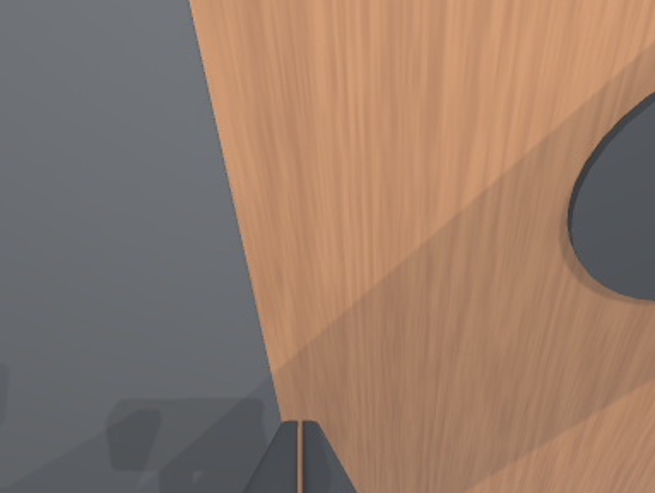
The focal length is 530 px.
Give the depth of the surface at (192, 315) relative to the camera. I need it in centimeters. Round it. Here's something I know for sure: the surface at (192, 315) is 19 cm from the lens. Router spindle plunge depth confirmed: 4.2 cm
19
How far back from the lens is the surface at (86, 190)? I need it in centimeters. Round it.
16
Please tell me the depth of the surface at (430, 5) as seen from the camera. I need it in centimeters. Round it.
13
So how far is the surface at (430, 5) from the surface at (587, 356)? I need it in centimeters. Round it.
14
